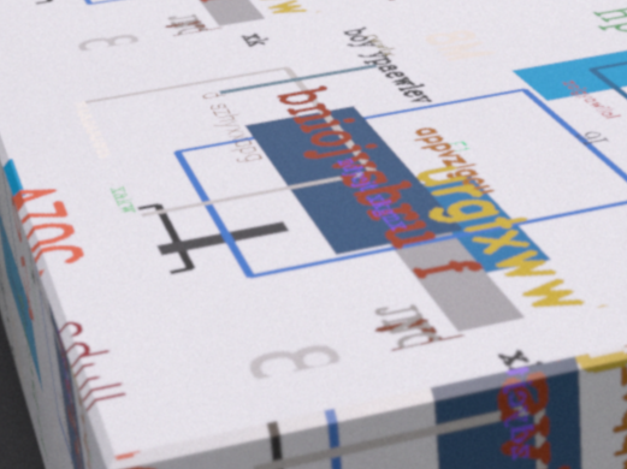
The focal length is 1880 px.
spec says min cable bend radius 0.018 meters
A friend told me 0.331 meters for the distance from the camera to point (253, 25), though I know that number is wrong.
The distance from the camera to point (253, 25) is 0.235 meters.
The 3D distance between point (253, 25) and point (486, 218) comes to 0.067 meters.
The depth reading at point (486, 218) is 0.178 meters.
